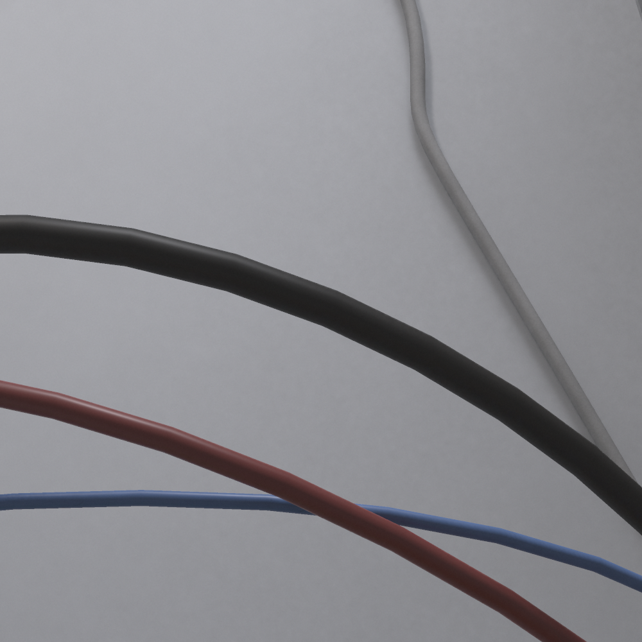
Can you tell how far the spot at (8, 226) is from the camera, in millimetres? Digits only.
379
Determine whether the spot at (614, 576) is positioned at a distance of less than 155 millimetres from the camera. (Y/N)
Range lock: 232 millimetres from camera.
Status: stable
N
